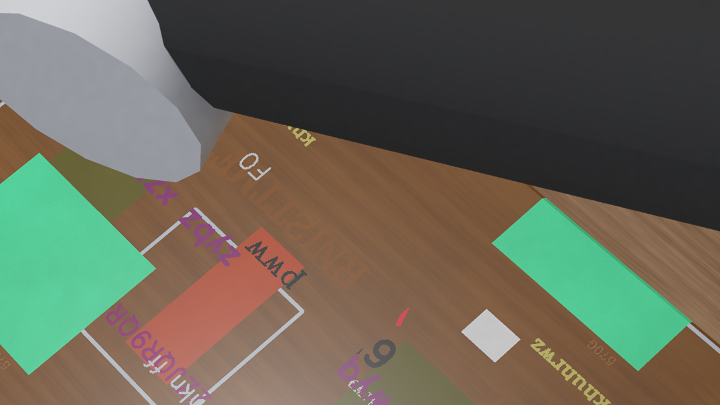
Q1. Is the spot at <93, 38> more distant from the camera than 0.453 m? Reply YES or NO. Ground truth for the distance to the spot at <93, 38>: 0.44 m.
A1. NO

